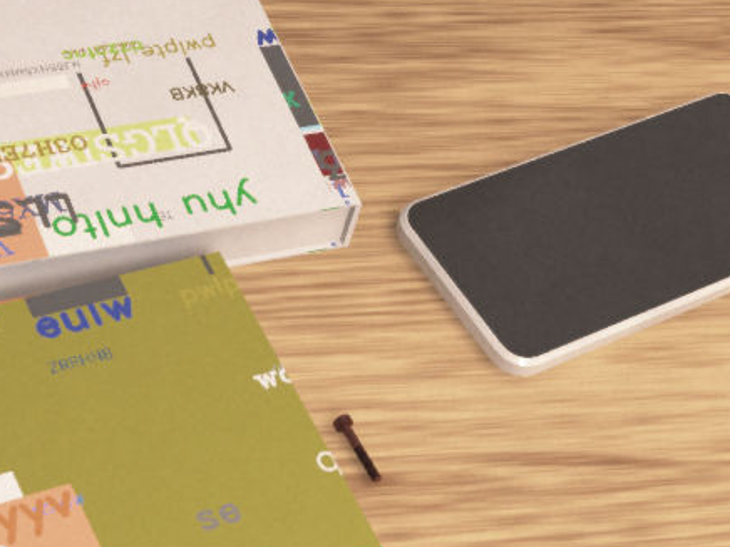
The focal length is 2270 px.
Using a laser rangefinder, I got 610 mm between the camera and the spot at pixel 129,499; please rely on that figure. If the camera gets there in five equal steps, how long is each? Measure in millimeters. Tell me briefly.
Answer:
It works out to 122 mm.
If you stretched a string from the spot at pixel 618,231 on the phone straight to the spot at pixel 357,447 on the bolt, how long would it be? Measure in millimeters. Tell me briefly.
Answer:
I get 126 mm.
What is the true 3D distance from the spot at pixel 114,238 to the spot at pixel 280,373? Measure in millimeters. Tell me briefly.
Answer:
It comes to 63 mm.
